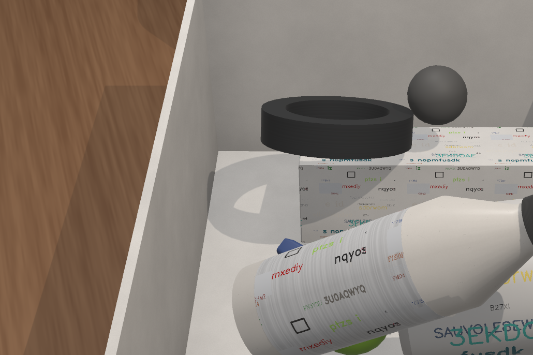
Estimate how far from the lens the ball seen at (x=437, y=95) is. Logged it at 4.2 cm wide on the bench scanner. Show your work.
True size ≈ 4.2 cm, as given
Opposite edges: (407, 95), (467, 95)
Apparent size = 467 − 407 = 60 px
Focal length ≈ 1140 px
Distance from the camera = focal length × true size ÷ apparent size = 1140 × 4.2 ÷ 60 = 79.8 cm
